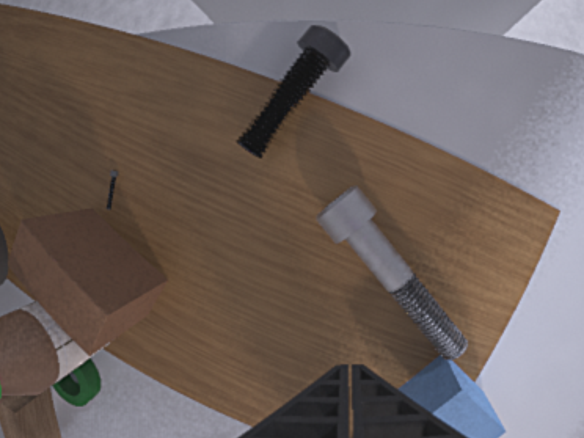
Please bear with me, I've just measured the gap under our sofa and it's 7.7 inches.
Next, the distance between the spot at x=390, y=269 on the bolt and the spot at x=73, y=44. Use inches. 12 inches
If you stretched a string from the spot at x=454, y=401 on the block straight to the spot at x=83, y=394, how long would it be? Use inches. 12 inches
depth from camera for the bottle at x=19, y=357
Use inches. 6 inches
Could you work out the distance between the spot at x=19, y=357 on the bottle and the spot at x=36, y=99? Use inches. 8 inches
